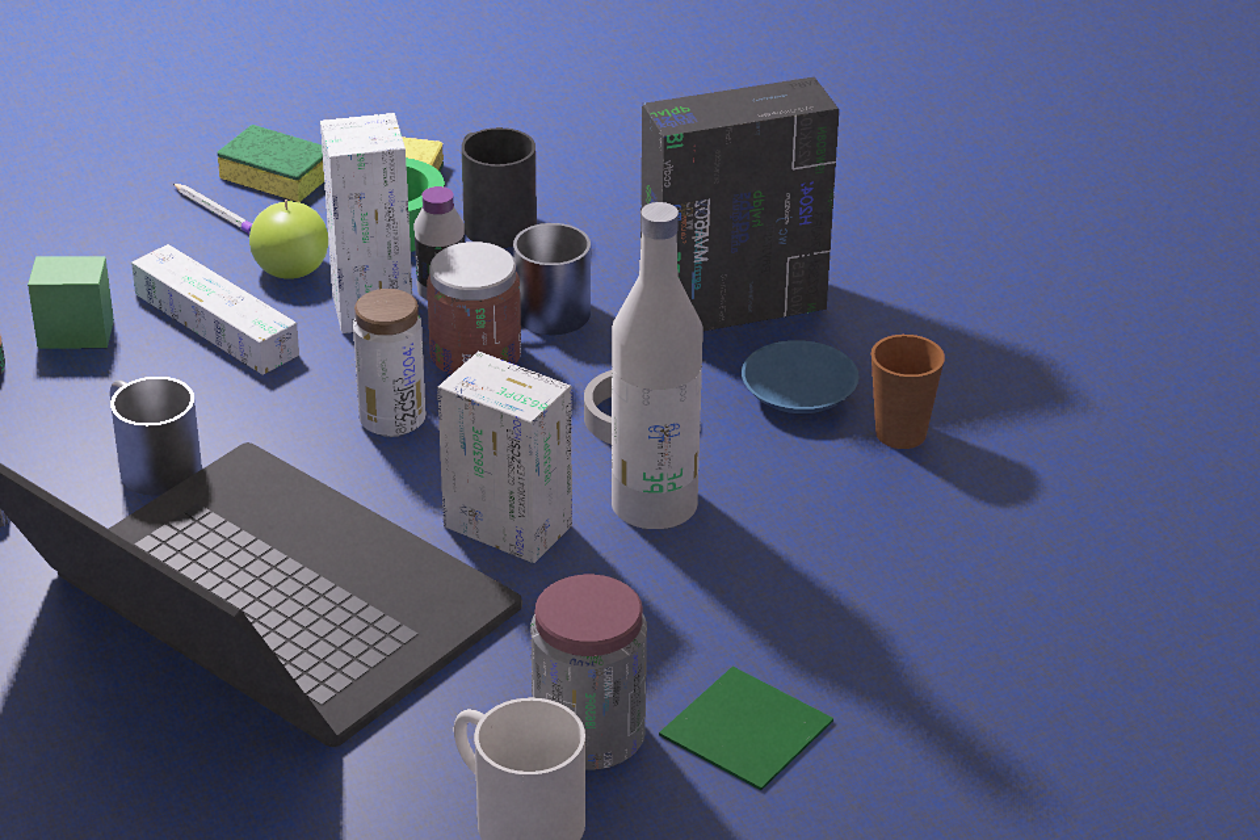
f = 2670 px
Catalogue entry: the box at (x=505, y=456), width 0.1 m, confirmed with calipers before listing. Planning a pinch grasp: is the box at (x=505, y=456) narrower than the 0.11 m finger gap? Yes
